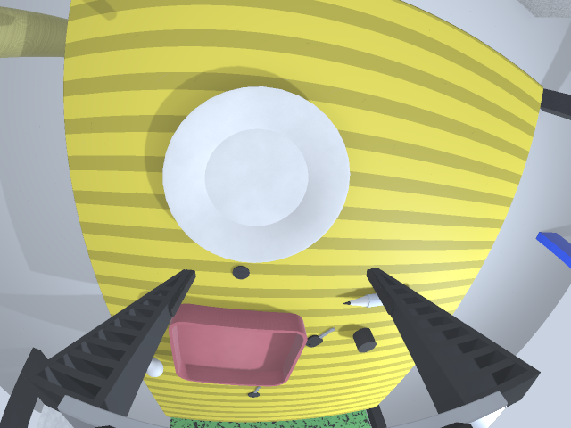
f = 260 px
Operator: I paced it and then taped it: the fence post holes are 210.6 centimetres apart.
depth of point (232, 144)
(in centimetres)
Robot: 23.3 centimetres
